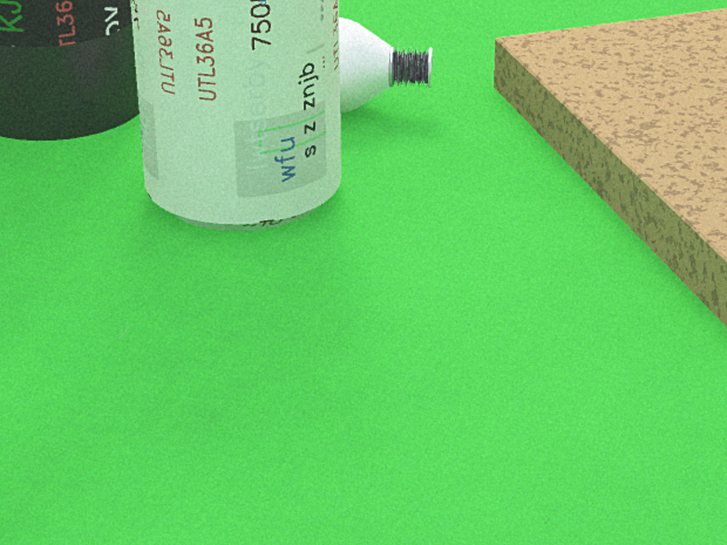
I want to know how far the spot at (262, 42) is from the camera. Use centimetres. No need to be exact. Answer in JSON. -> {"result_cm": 57}
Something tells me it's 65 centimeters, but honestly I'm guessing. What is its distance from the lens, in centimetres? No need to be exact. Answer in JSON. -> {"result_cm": 57}
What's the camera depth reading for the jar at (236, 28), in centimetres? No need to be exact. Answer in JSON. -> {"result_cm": 56}
